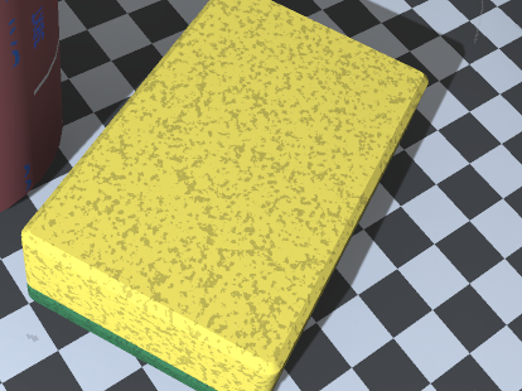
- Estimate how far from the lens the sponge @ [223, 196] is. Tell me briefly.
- About 21.6 cm.
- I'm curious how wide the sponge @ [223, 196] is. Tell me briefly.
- My estimate is 6.6 cm.
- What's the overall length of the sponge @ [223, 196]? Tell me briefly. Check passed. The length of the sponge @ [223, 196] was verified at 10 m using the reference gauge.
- I think there's been a mix-up: it looks like 10.5 cm, not 10 m.
